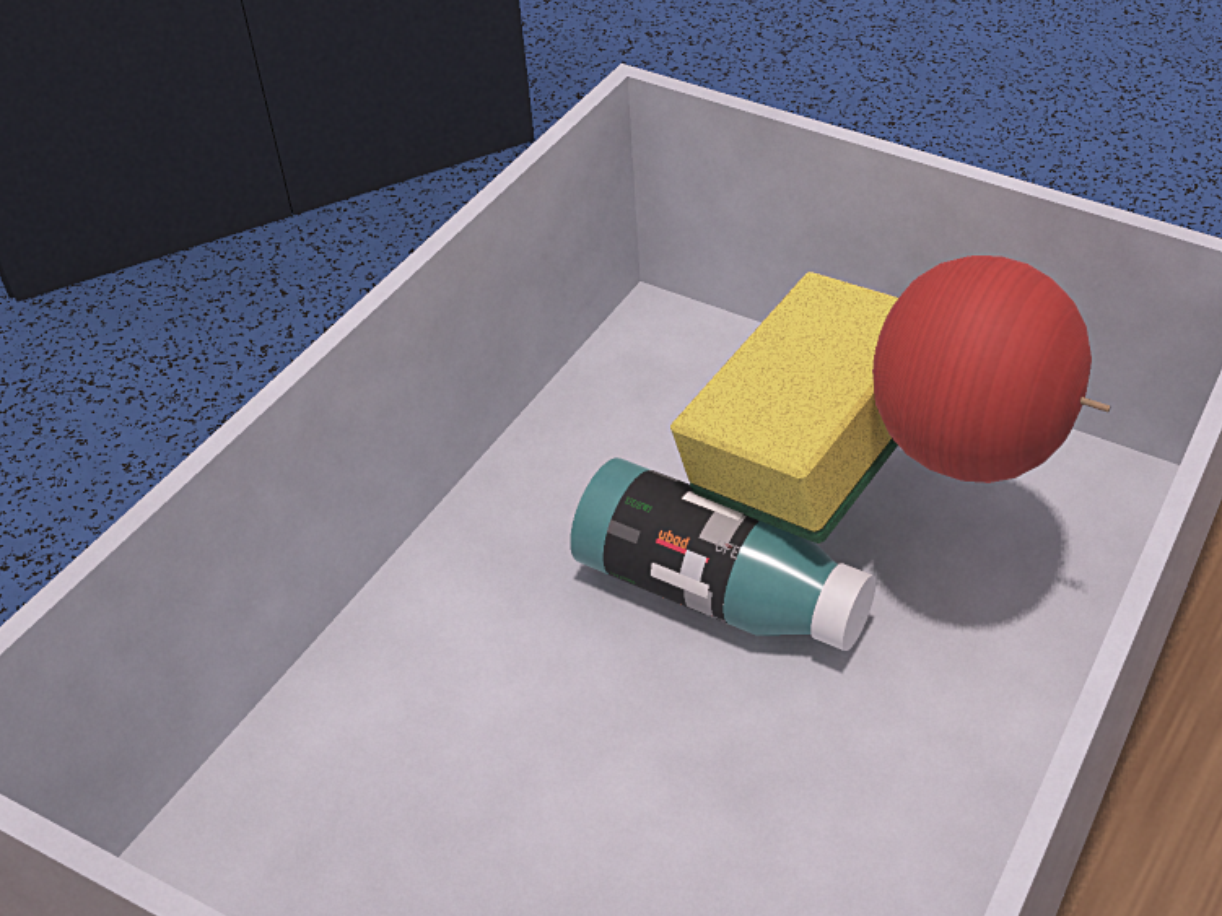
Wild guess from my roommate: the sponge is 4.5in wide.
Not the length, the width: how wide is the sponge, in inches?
2.8in.

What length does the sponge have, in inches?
4in.

